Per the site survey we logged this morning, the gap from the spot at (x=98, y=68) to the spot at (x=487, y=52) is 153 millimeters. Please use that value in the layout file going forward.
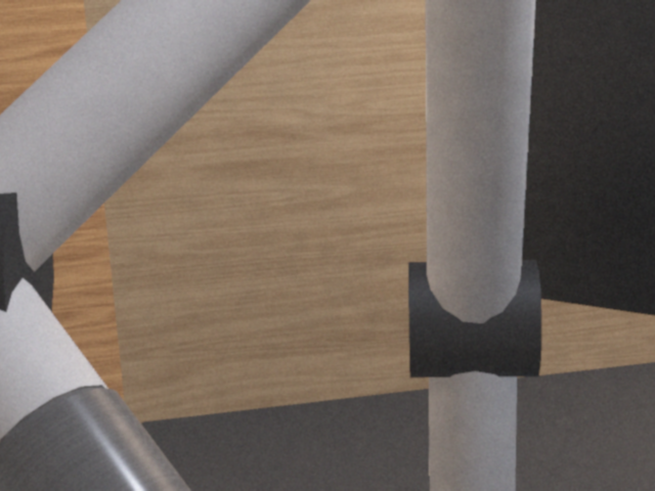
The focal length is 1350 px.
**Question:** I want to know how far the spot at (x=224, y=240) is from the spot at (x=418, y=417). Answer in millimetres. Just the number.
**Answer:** 156

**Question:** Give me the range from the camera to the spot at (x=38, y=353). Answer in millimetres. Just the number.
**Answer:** 348

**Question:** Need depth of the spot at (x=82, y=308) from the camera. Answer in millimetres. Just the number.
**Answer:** 1952

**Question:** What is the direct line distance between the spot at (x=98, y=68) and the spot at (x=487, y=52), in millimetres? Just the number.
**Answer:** 153

